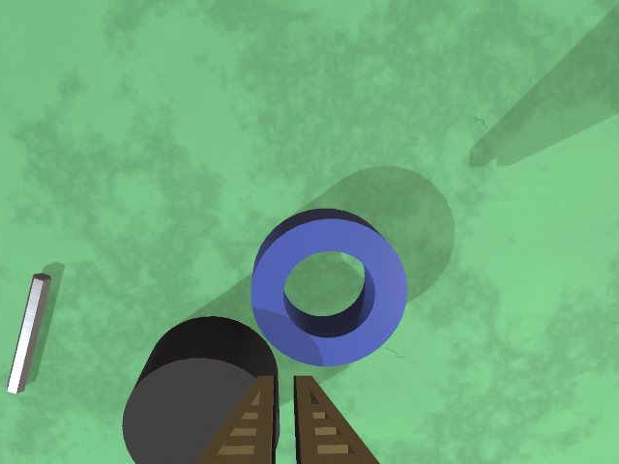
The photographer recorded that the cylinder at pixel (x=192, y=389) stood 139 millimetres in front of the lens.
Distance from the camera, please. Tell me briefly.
It's 139 millimetres.

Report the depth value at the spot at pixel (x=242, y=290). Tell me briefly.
164 millimetres from the camera.

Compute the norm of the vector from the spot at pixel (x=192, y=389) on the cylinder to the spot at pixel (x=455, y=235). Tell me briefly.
98 millimetres

